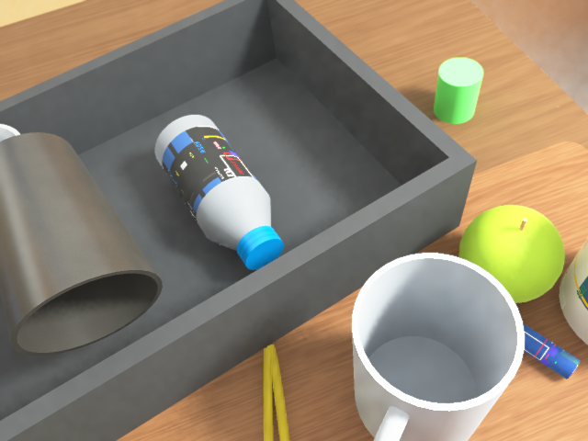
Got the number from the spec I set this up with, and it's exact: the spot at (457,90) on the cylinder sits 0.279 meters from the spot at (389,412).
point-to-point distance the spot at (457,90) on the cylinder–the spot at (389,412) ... 0.279 meters
